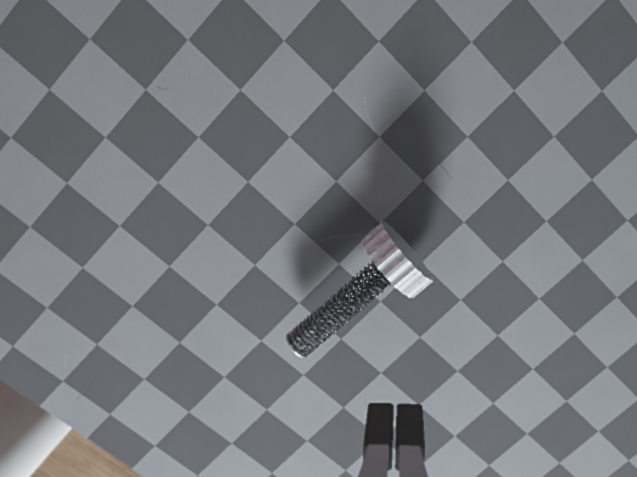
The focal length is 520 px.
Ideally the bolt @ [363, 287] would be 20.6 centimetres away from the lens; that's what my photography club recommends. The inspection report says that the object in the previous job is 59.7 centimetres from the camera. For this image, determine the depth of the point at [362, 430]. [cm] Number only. 22.6
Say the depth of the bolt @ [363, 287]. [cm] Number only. 18.9
